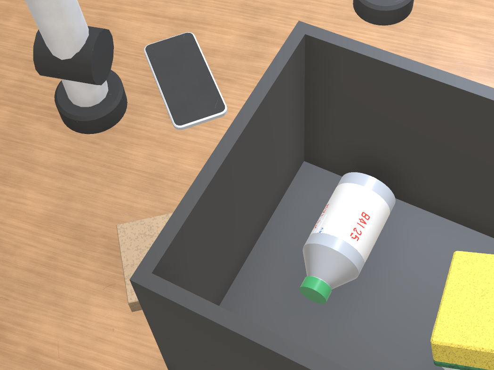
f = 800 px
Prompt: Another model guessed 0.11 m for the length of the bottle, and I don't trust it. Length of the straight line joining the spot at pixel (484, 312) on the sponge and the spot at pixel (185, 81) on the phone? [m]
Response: 0.48 m

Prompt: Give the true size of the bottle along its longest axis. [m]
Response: 0.14 m

